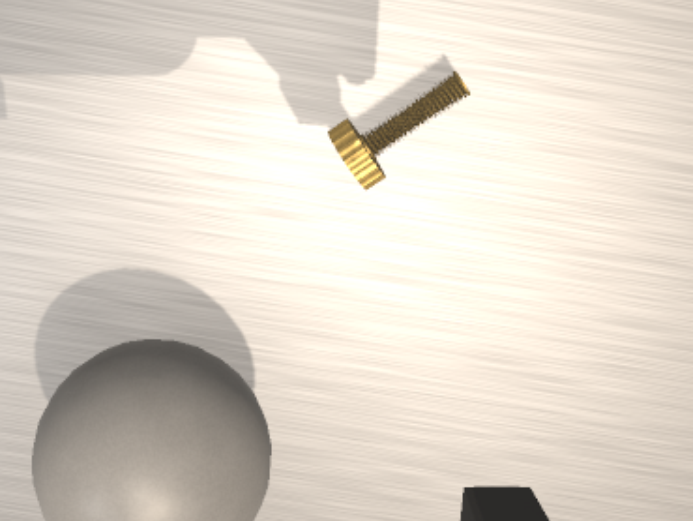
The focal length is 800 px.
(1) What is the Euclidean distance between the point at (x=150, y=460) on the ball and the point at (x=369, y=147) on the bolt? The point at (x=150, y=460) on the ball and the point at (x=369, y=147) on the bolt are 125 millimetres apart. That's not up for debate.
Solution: 125 millimetres
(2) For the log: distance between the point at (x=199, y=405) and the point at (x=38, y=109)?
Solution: I get 121 millimetres.
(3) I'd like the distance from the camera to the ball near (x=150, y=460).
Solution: The depth is 241 millimetres.
